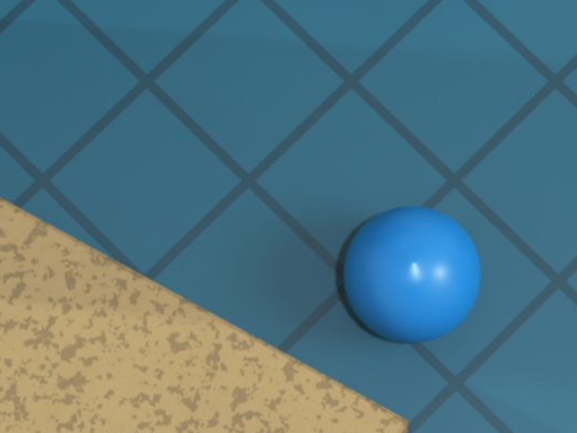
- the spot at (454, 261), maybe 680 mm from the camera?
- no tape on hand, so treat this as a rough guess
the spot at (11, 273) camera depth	644 mm
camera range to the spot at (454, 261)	645 mm
